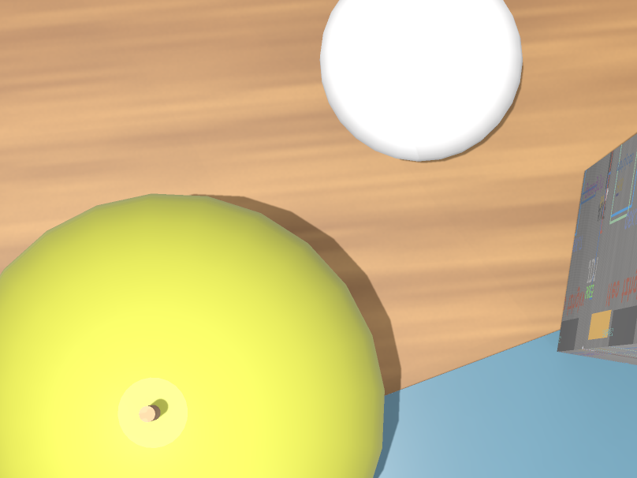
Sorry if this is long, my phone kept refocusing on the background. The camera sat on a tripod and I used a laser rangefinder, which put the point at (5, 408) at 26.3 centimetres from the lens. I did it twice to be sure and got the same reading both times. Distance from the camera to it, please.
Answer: 26.3 centimetres
